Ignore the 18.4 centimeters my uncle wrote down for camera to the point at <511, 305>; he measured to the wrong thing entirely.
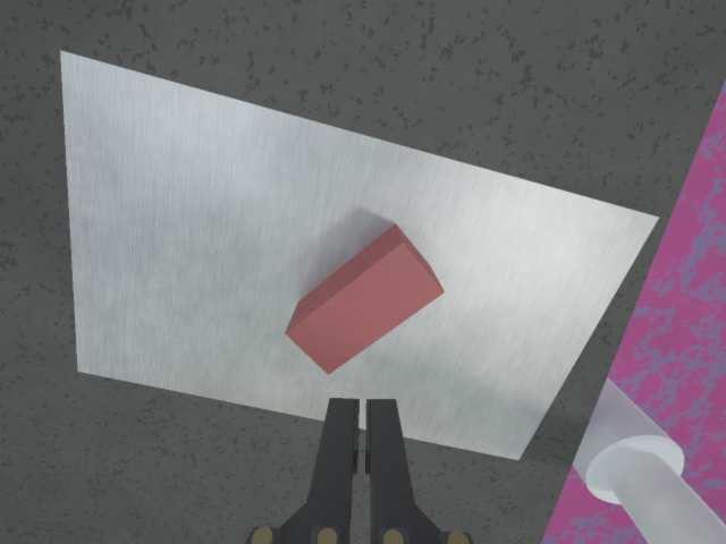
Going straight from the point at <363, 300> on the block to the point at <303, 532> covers 14.5 centimeters.
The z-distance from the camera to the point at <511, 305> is 27.7 centimeters.
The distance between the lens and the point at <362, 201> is 24.7 centimeters.
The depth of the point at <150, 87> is 22.1 centimeters.
